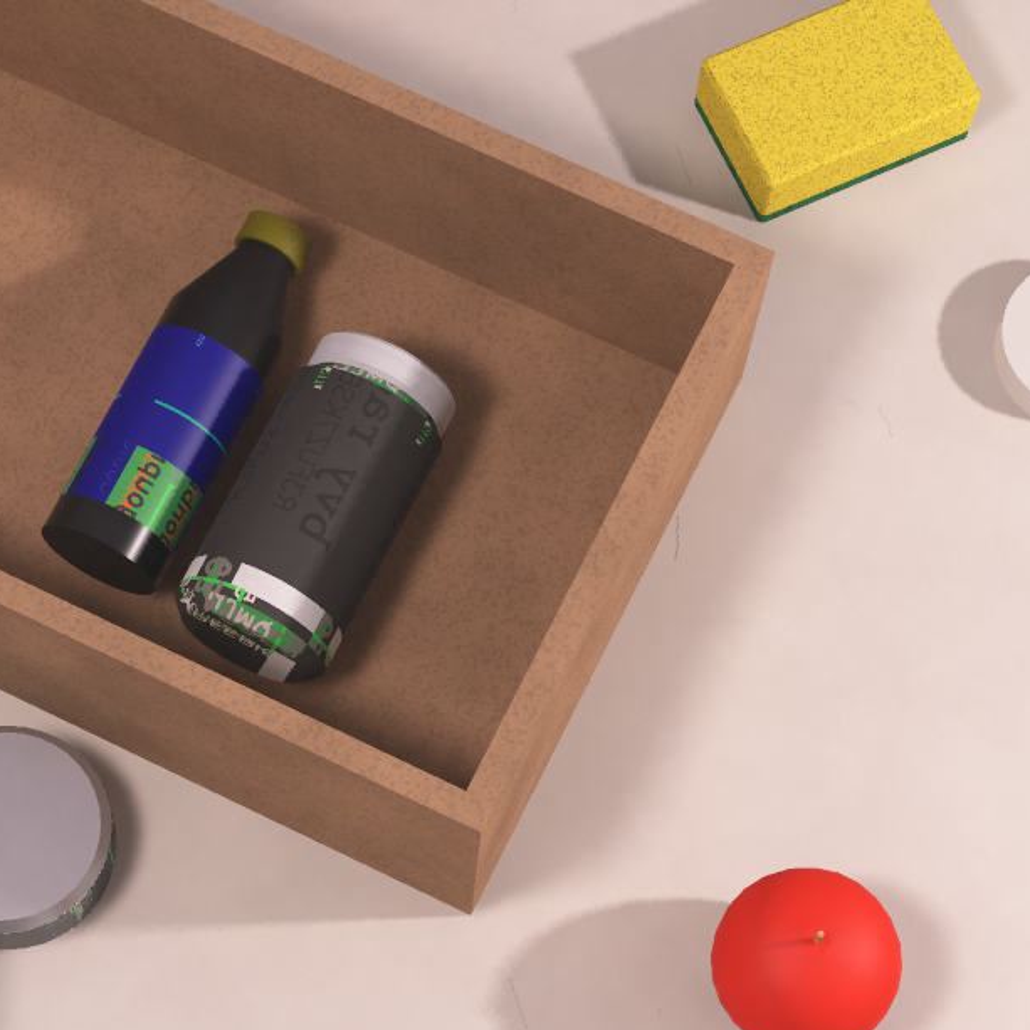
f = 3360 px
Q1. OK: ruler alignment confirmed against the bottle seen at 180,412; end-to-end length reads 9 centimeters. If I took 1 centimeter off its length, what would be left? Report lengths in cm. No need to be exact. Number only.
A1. 8

